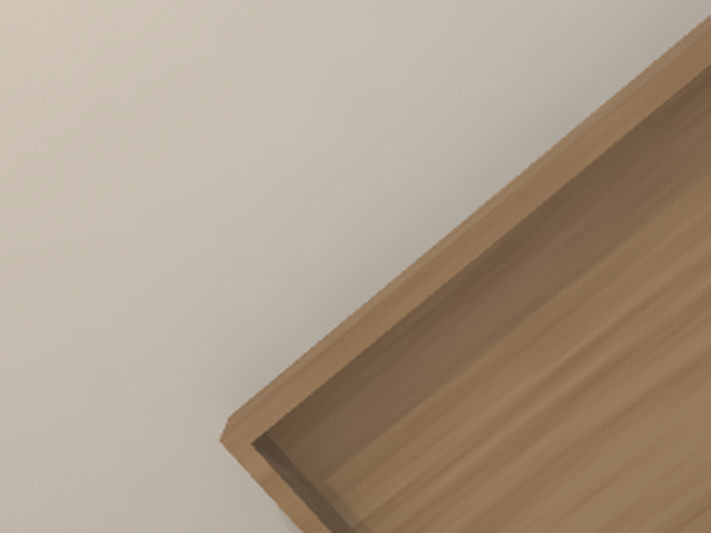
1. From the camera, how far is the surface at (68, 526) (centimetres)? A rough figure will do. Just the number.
24
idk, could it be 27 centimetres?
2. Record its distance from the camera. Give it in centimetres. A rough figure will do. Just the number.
24
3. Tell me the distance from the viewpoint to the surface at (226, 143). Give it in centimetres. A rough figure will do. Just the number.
22
